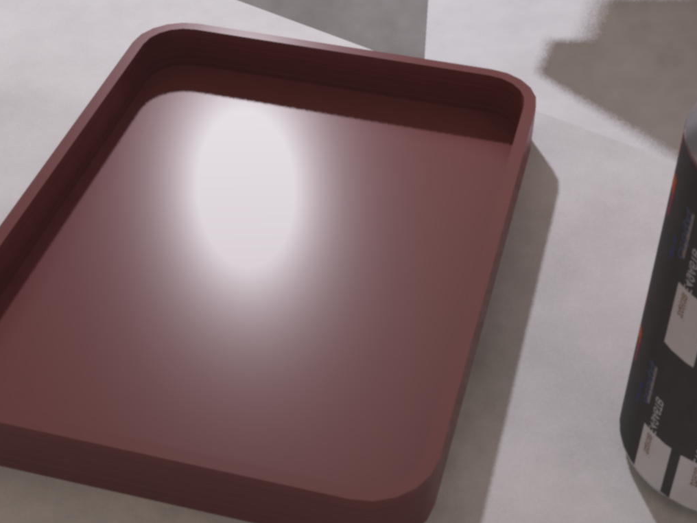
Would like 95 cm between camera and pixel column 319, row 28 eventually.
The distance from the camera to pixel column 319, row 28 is 81 cm.
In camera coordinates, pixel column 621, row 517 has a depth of 40 cm.
